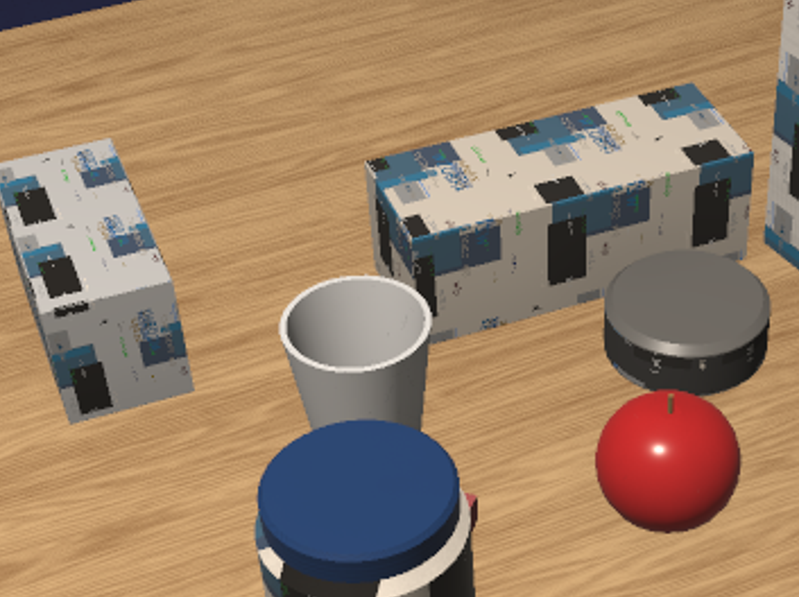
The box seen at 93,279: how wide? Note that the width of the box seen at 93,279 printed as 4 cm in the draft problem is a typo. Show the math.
Distance ≈ 88.2 cm
Endpoints: (28, 299), (159, 256)
Size in the image = √((159 - 28)² + (299 - 256)²) = 138 px
Focal length ≈ 1830 px
Physical size = distance · size in the image / focal length = 88.2 · 138 / 1830 = 6.7 cm
